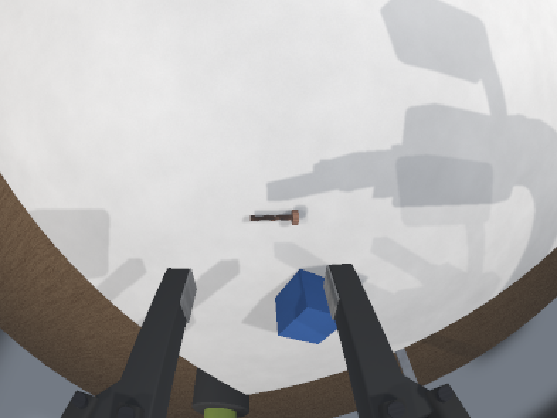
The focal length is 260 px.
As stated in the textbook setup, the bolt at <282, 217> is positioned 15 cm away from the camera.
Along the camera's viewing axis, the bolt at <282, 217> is 15 cm out.
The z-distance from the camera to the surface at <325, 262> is 17.8 cm.
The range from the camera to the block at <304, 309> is 15.1 cm.
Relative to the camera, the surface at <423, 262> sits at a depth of 19 cm.
